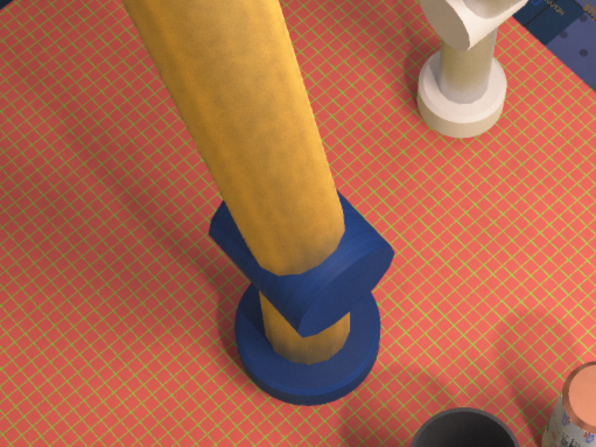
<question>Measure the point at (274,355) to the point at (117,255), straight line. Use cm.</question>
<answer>Around 16.6 centimeters.</answer>
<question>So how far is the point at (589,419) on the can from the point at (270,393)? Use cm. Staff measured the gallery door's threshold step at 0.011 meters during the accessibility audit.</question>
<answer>Around 26.3 centimeters.</answer>
